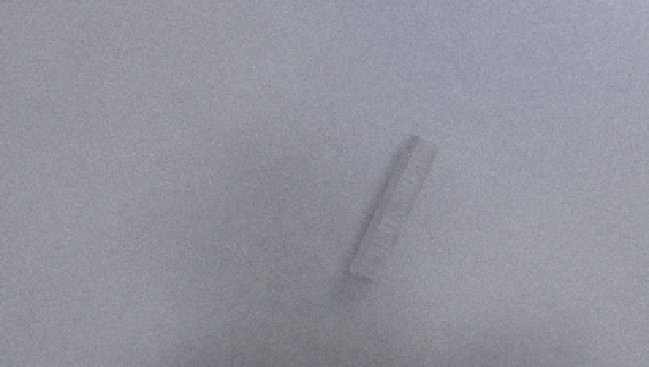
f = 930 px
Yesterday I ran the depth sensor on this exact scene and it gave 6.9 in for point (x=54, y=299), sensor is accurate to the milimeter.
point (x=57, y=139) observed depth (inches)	7
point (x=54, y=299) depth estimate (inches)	6.9
